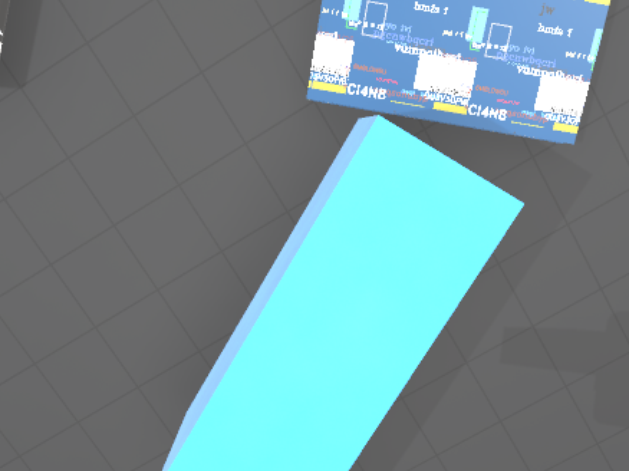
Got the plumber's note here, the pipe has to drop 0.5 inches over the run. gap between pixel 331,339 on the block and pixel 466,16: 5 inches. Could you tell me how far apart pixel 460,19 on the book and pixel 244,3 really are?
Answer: It comes to 3.1 inches.
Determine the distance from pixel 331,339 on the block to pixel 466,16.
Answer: Straight line: 5 inches.
